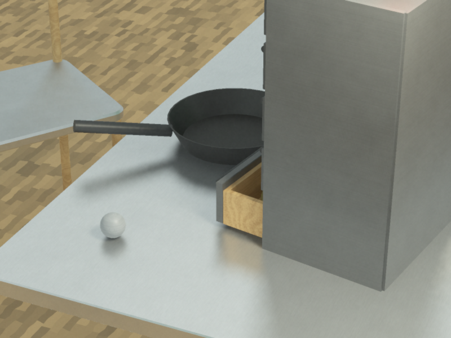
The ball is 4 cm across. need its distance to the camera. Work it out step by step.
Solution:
Physical span ≈ 4.0 cm, as given
Endpoints: (100, 225), (125, 225)
Span in pixels = 125 - 100 = 25 px
Focal length ≈ 1130 px
Depth = focal length × physical span / span in pixels = 1130 × 4.0 / 25 = 180.8 cm
